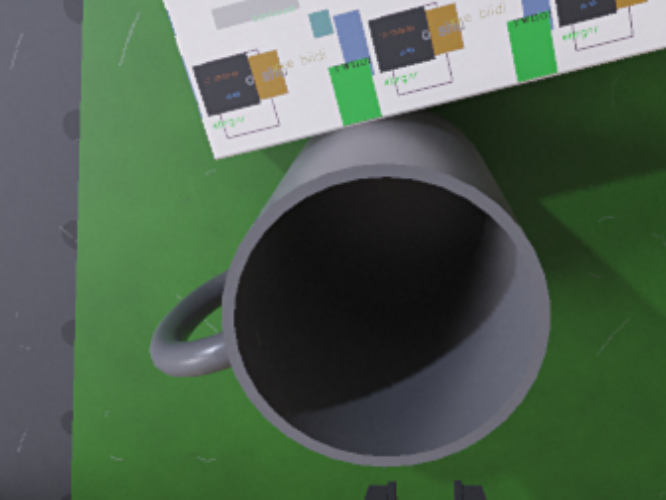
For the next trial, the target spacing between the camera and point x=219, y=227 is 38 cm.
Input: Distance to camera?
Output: 29.1 cm
